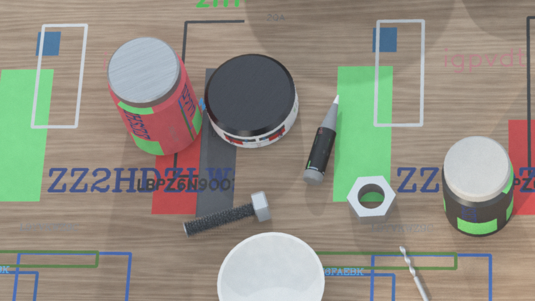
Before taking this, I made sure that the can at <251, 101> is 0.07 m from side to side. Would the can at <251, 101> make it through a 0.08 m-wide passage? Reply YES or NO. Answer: YES
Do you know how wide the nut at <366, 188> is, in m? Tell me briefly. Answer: 0.04 m wide.
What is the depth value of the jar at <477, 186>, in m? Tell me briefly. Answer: Depth: 1.25 m.
